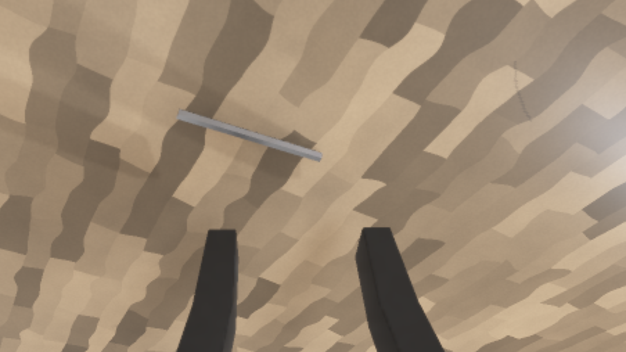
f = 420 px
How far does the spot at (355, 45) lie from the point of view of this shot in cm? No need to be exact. 11 centimetres
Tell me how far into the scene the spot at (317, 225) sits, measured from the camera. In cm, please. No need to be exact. 15 centimetres
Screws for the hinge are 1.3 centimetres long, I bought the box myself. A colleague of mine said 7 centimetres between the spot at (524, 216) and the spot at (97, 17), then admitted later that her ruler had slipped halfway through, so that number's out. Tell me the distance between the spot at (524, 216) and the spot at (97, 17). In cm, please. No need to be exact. 15 centimetres
